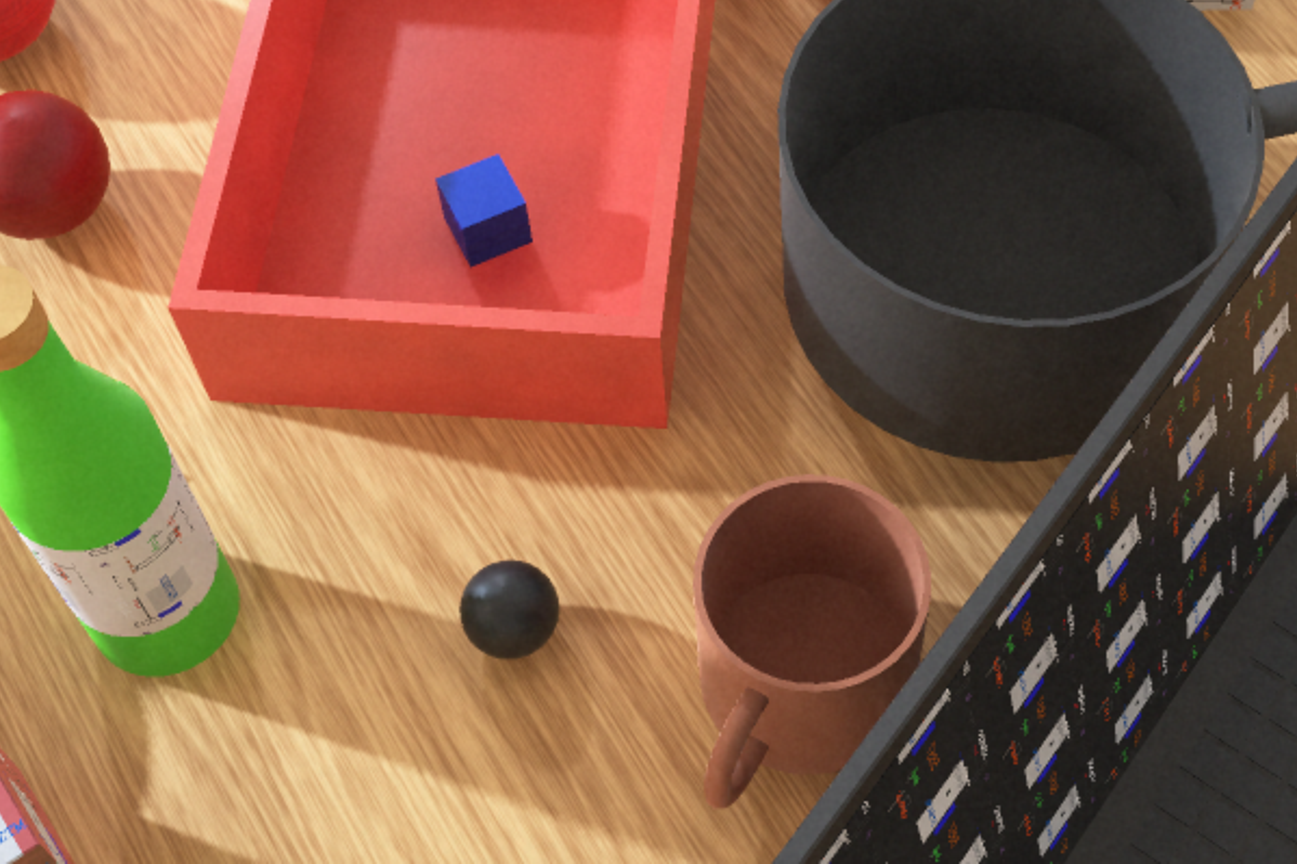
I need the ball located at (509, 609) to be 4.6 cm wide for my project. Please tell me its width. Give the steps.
Distance from the camera ≈ 81.5 cm
Edges: (460, 610), (557, 610)
Size in the image = 557 − 460 = 97 px
Focal length ≈ 2060 px
Physical size = distance from the camera × size in the image / focal length = 81.5 × 97 / 2060 = 3.8 cm
